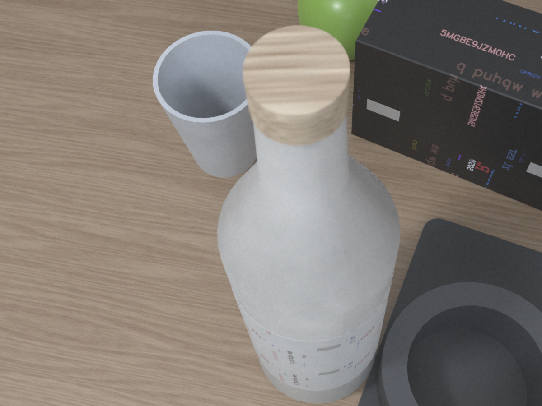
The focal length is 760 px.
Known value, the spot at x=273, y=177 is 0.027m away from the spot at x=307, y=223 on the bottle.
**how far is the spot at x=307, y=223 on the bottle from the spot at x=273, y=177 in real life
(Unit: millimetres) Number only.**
27

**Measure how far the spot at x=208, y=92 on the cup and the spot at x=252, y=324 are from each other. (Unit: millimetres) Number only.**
219

